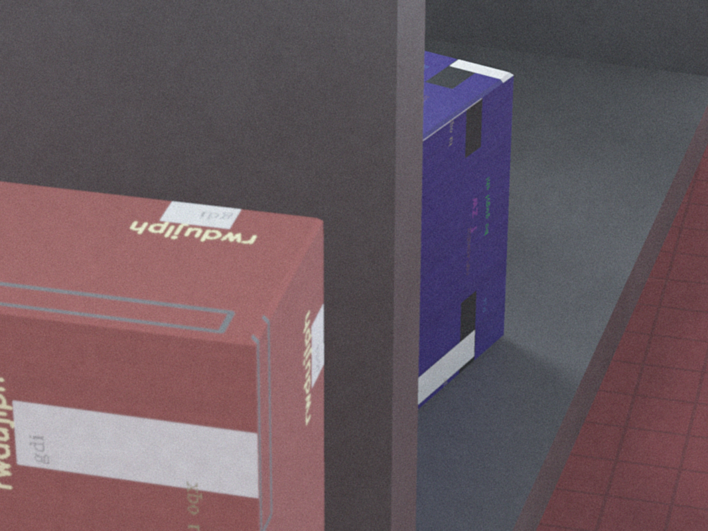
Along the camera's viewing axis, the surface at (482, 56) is 0.81 m out.
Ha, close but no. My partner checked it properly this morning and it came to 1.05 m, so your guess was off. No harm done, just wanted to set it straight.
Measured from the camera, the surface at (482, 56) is 1.05 m away.
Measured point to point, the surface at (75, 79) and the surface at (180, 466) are 0.15 m apart.
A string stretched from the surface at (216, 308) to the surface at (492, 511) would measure 0.34 m.
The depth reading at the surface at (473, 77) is 0.79 m.
